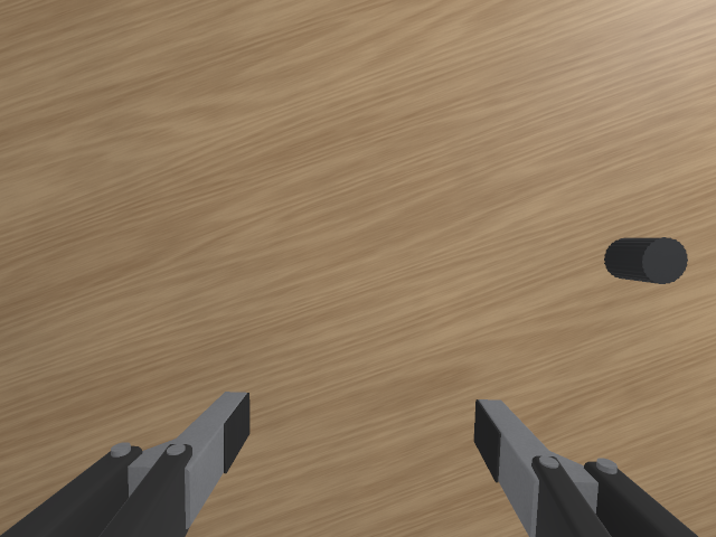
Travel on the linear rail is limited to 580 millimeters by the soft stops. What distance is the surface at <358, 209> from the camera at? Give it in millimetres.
161 millimetres
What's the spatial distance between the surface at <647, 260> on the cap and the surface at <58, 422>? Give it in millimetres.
258 millimetres
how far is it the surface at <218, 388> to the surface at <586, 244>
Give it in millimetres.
177 millimetres
